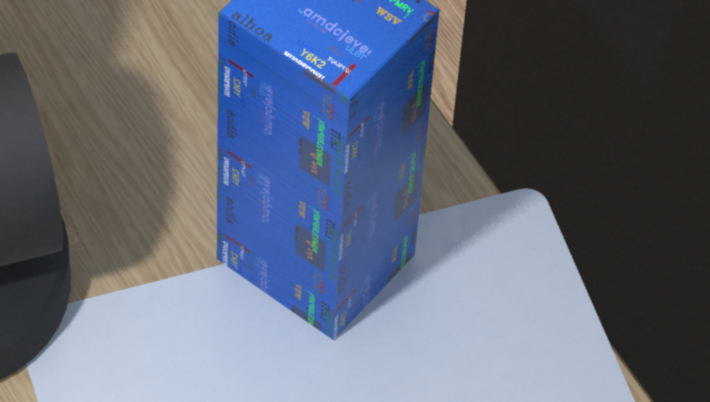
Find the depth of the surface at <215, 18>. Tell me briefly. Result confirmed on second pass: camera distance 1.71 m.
That's 1.71 m.
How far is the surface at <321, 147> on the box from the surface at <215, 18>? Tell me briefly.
It comes to 0.26 m.
